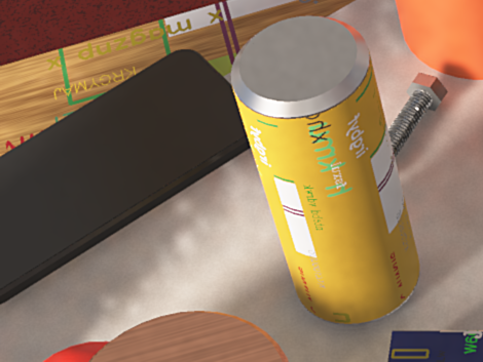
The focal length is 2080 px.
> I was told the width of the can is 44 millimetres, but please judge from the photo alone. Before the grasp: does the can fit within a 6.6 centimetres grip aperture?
Yes
